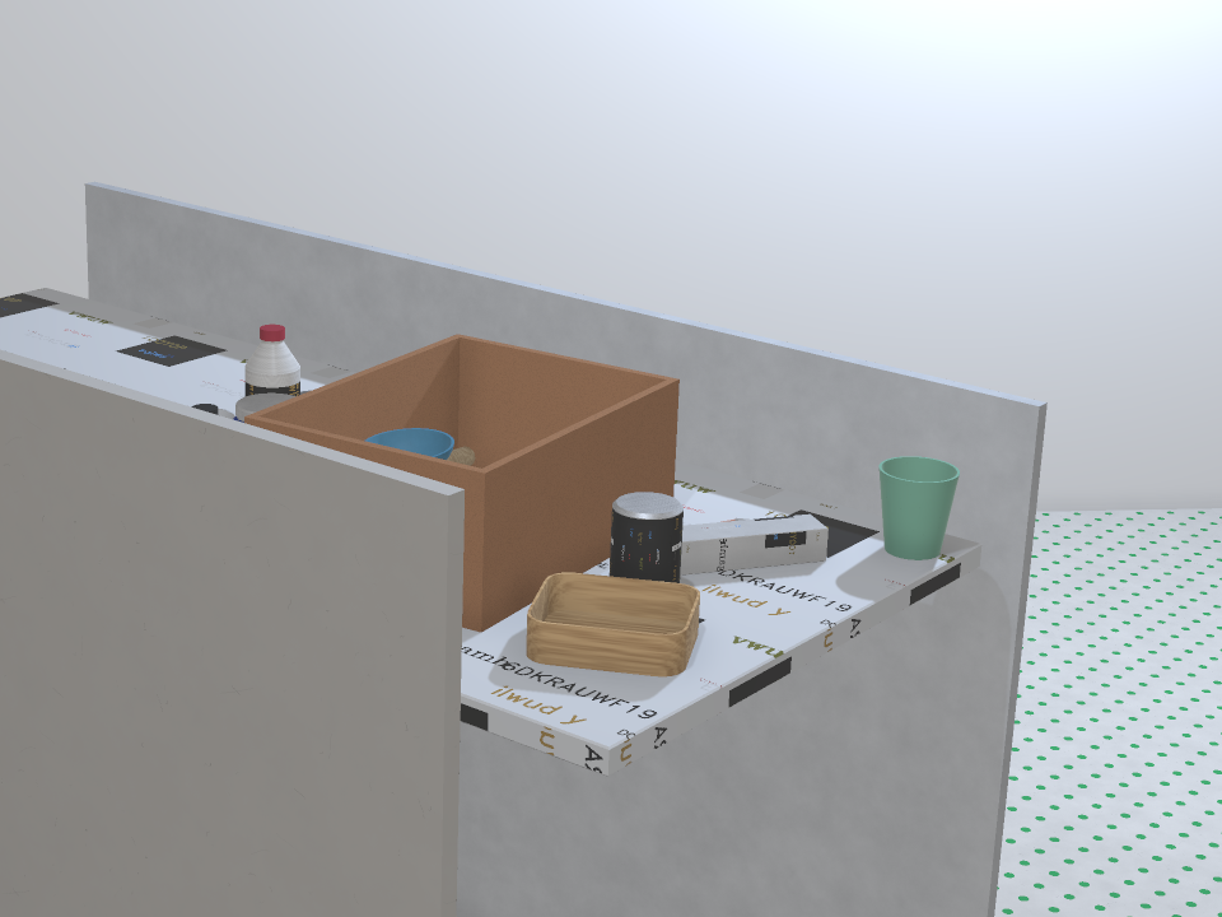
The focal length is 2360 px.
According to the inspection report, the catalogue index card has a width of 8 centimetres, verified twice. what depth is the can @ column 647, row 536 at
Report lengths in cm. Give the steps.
Actual span ≈ 7.2 cm
Edges: (612, 534), (682, 538)
Apparent span = √((682 - 612)² + (538 - 534)²) = 70 px
Depth = focal length × actual span / apparent span = 2360 × 7.2 / 70 = 242.7 cm
